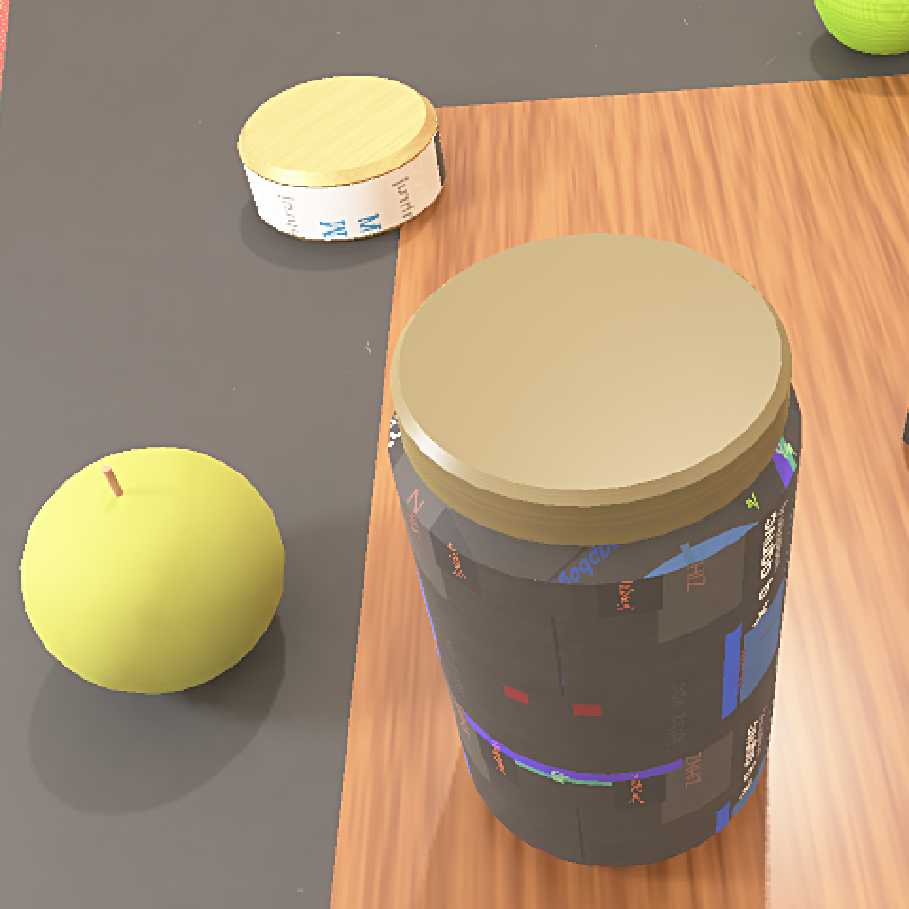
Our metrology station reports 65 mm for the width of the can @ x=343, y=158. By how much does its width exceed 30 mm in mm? 35
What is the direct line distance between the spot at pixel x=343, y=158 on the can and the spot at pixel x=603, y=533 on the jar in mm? 258
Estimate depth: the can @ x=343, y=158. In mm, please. 388
